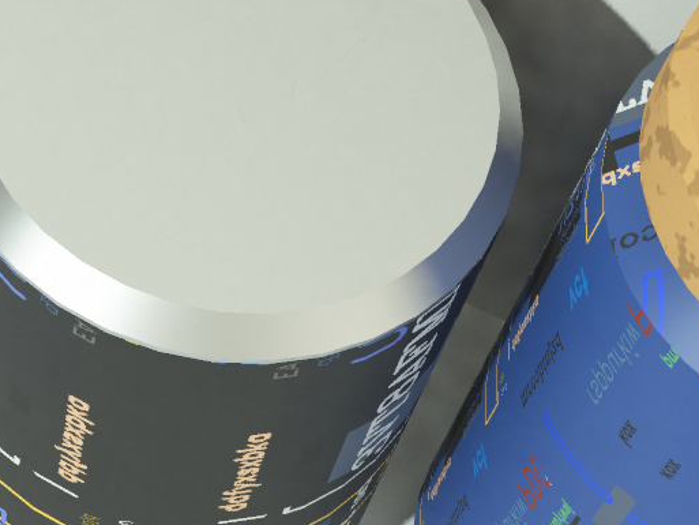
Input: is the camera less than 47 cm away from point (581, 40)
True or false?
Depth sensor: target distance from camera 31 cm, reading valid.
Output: true
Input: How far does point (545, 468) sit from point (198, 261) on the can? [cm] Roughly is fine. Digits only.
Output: 6
